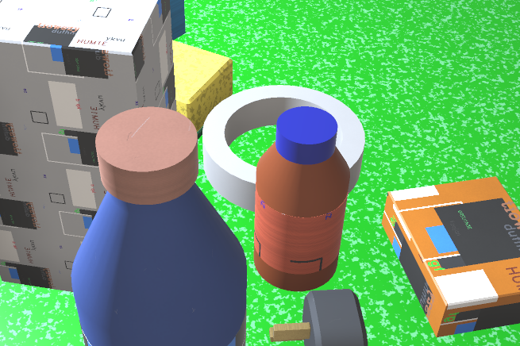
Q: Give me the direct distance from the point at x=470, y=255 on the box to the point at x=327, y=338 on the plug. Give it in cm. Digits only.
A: 10.3
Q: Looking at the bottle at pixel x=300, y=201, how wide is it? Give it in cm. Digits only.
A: 4.6
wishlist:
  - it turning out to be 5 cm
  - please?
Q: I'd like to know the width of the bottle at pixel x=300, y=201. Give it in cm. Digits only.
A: 4.6
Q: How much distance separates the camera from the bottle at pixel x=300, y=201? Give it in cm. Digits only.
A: 37.7
